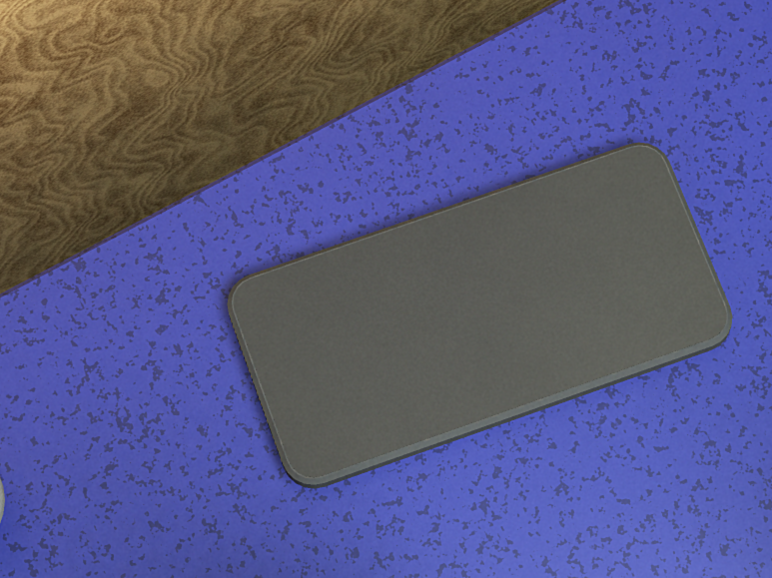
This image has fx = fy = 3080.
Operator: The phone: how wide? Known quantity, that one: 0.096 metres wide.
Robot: 0.096 metres.
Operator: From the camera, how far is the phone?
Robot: 1.29 metres.
